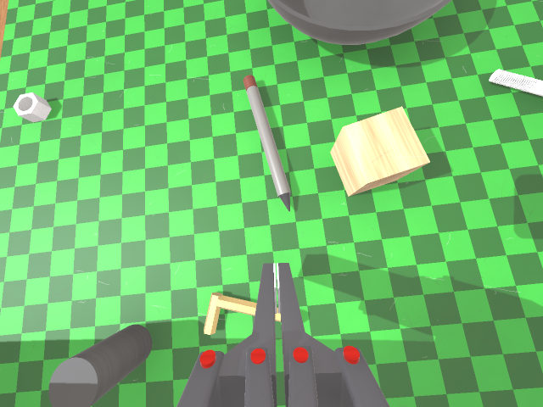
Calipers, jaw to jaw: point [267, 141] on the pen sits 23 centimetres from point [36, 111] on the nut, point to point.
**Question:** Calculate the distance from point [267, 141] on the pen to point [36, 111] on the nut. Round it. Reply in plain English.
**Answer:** The distance from point [267, 141] on the pen to point [36, 111] on the nut is 23 centimetres.

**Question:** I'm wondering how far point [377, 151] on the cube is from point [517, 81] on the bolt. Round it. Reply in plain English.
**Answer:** The distance from point [517, 81] on the bolt to point [377, 151] on the cube is 15 centimetres.

